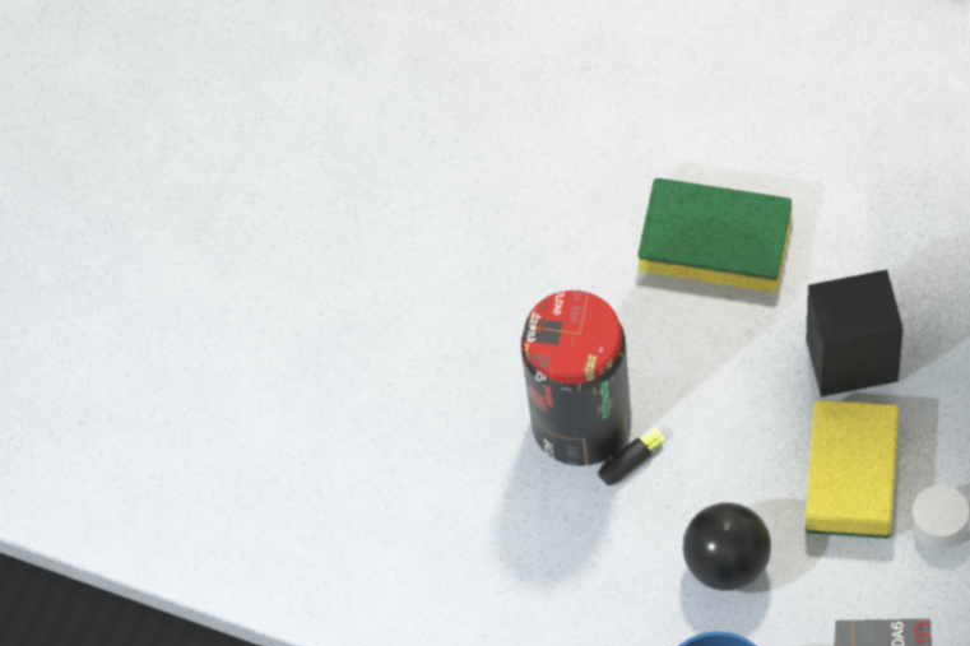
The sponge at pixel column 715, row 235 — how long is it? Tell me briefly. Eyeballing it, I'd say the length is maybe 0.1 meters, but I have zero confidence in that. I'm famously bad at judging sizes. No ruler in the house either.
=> Roughly 0.11 meters.
